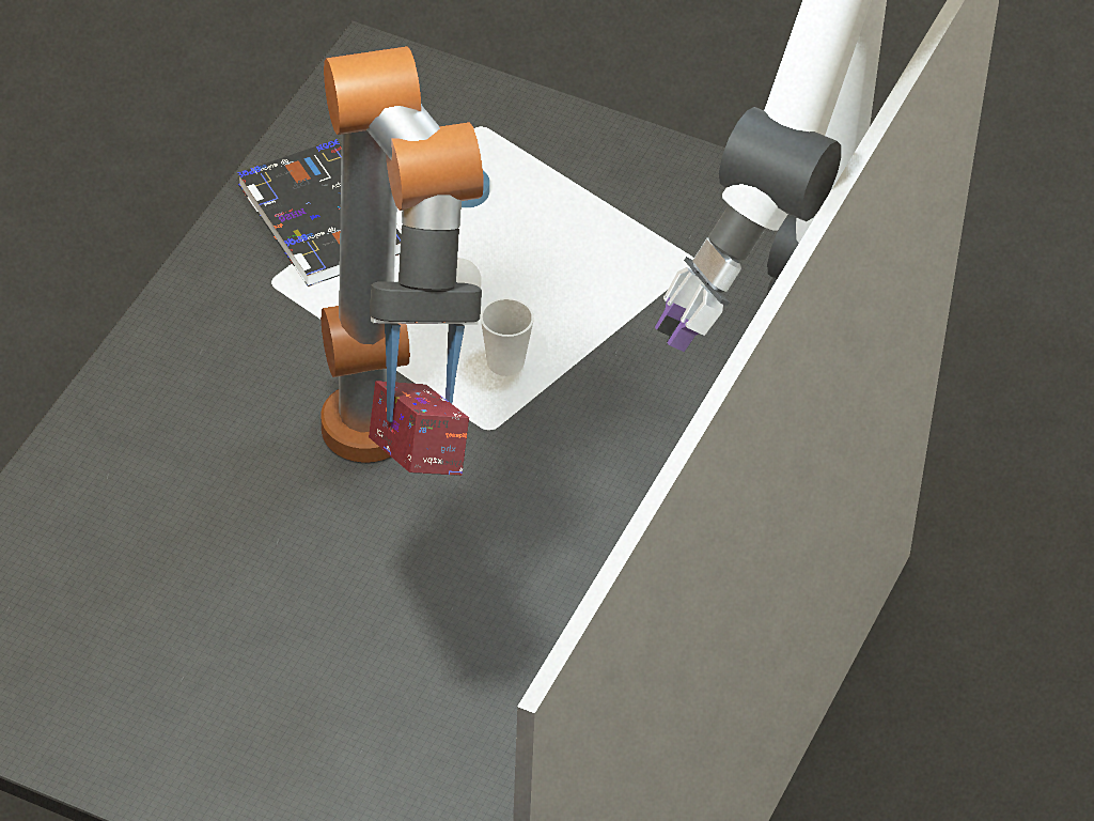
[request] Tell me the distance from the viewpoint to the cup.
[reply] 4.76 m
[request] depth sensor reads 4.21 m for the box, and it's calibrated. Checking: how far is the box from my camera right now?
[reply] 4.21 m
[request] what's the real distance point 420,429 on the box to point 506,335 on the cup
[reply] 0.58 m
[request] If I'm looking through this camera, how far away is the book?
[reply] 5.01 m
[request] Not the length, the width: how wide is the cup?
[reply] 0.06 m
